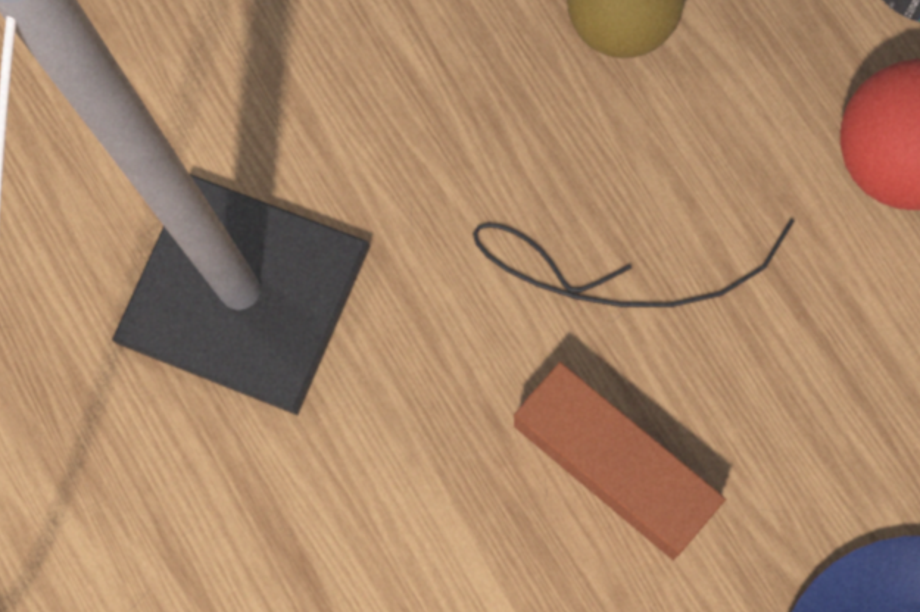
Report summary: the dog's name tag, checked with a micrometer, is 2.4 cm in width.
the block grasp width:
4.3 cm
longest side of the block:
11.3 cm
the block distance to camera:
80.6 cm
